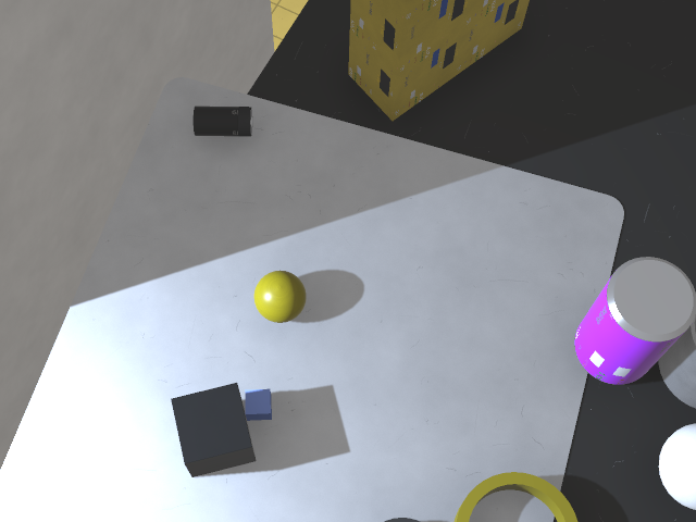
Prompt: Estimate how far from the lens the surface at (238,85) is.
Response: ~166.5 cm

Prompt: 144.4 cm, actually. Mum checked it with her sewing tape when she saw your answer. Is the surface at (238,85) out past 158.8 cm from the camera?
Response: no

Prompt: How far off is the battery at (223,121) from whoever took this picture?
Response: ~83.7 cm

